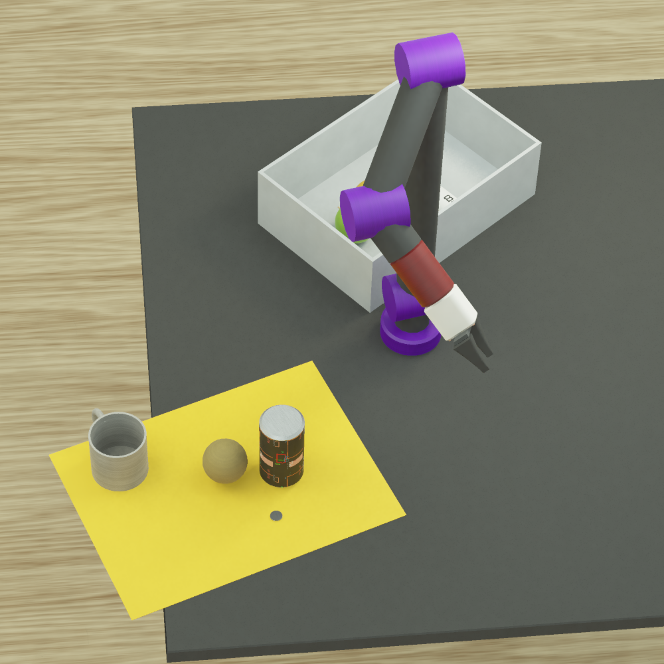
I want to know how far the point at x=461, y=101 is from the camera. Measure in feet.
About 12.6 ft
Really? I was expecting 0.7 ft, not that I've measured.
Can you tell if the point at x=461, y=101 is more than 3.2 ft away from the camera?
Yes
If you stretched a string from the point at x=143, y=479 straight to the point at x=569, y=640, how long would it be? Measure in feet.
About 4 ft
